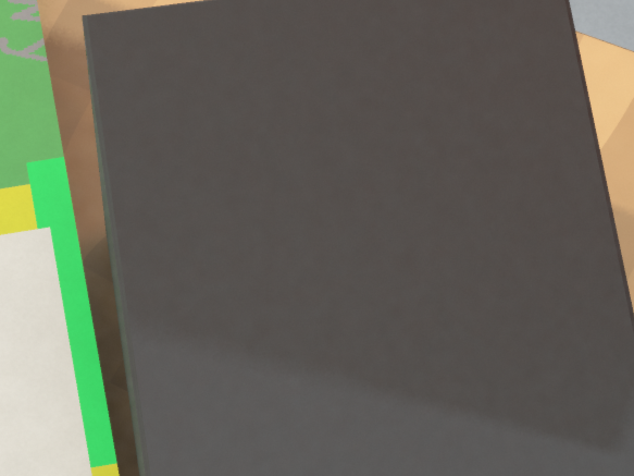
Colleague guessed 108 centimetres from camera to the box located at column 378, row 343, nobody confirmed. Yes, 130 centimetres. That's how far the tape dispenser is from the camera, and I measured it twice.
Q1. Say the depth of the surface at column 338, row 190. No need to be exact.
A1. Depth: 61 centimetres.

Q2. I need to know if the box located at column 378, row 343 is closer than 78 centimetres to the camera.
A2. Yep

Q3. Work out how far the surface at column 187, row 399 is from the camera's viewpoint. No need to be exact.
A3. It's 59 centimetres away.

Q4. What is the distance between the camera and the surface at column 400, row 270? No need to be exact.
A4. That's 60 centimetres.

